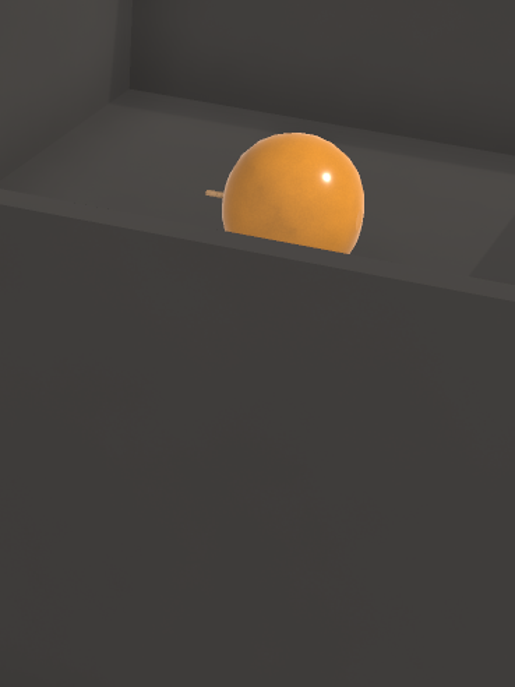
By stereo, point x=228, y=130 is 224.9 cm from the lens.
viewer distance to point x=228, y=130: 224.9 cm
